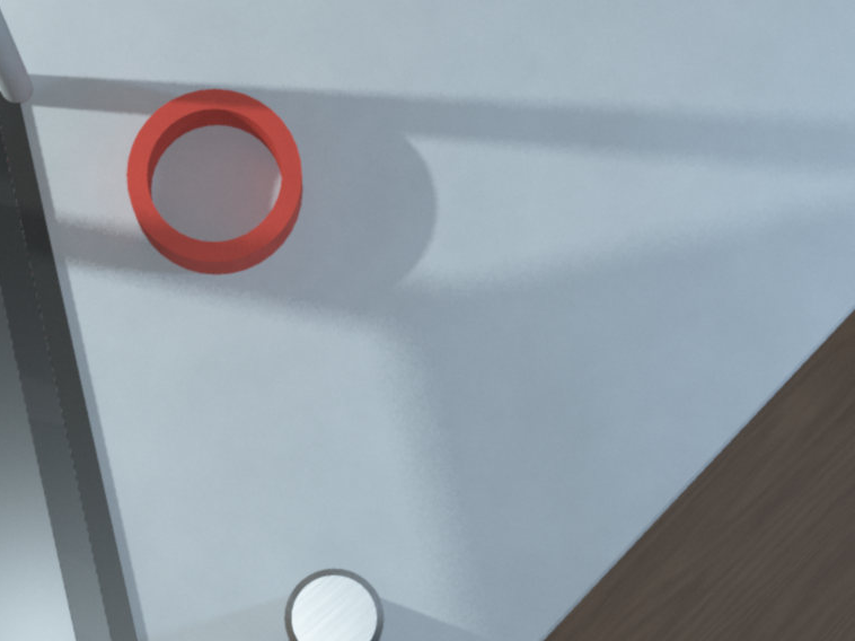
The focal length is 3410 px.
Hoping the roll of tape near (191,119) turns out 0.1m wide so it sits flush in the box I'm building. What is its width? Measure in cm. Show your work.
Distance ≈ 192.0 cm
Edge pixels: (128, 182), (301, 182)
Span in the image = 301 - 128 = 173 px
Physical span = distance * span in the image / focal length = 192.0 * 173 / 3410 = 9.7 cm
